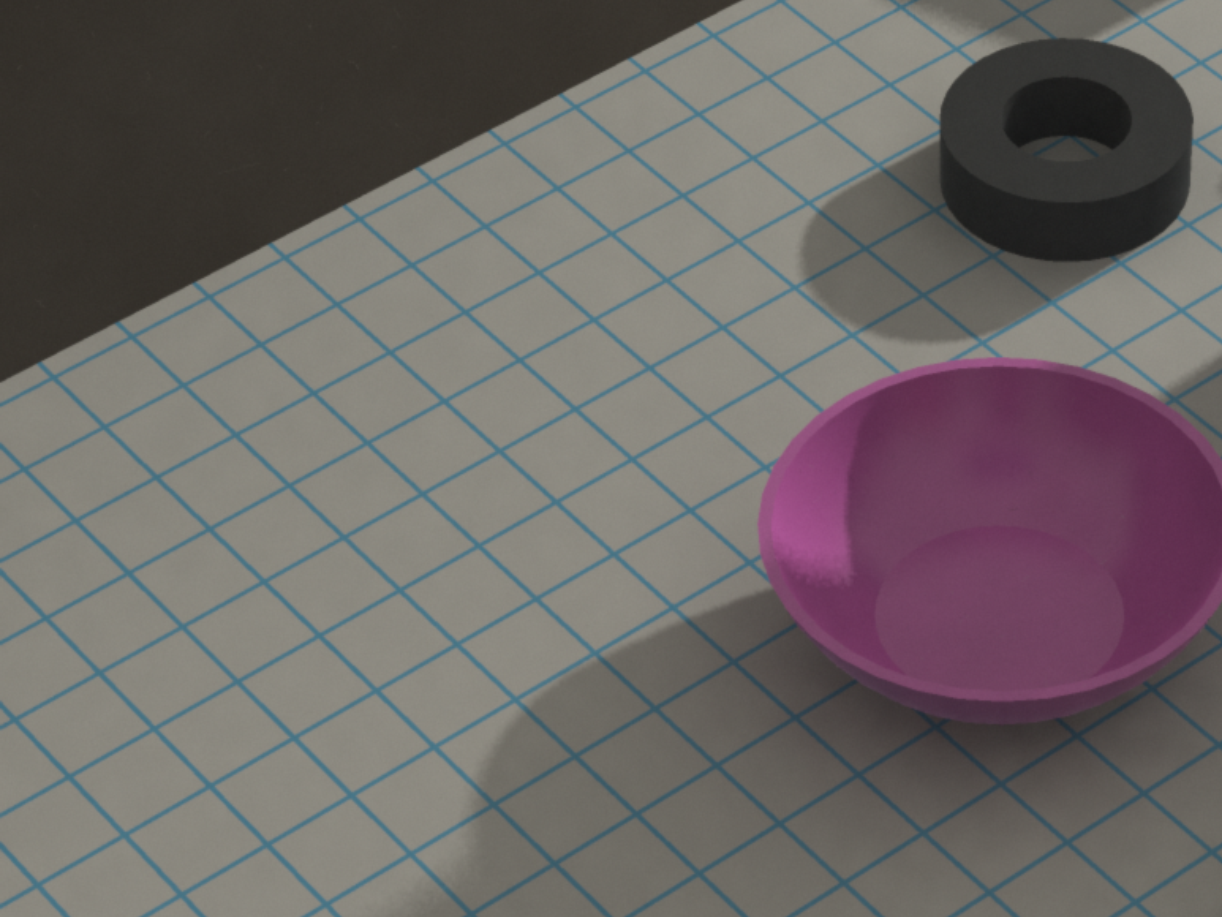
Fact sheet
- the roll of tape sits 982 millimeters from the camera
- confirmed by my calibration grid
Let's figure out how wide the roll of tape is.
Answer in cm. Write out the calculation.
Depth ≈ 98.2 cm, as given
Endpoints: (939, 150), (1191, 150)
Size in pixels = 1191 - 939 = 252 px
Focal length ≈ 4640 px
Physical size = depth * size in pixels / focal length = 98.2 * 252 / 4640 = 5.3 cm
